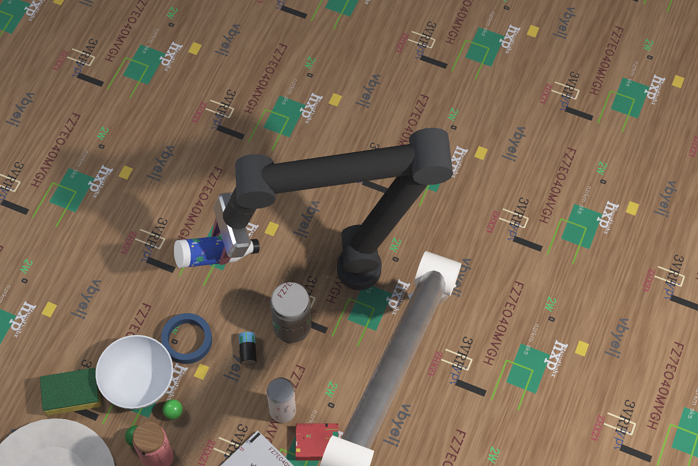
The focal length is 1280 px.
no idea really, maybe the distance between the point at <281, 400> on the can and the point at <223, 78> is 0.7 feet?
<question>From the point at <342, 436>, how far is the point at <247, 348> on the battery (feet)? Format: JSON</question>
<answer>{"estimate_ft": 2.1}</answer>
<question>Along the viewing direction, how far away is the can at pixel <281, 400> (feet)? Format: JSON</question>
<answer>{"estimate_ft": 8.1}</answer>
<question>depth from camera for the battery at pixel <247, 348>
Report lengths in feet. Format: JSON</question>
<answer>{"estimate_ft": 8.6}</answer>
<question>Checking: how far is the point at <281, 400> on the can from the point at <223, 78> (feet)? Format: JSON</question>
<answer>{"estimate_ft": 2.7}</answer>
